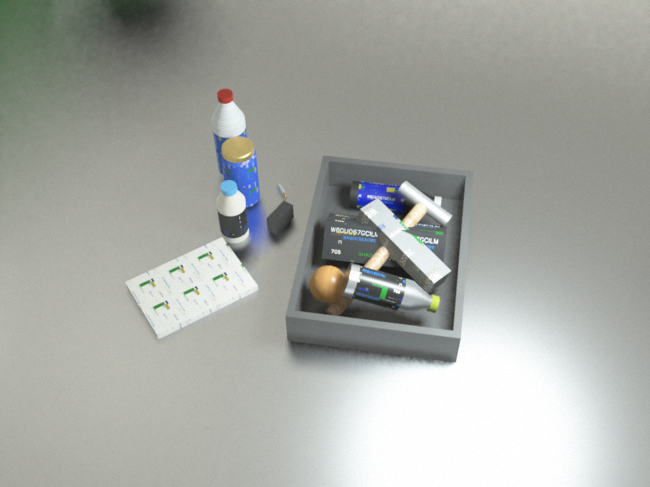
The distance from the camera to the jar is 5.4 feet.
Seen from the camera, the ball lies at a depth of 5 feet.
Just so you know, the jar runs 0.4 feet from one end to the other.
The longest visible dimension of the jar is 0.4 feet.
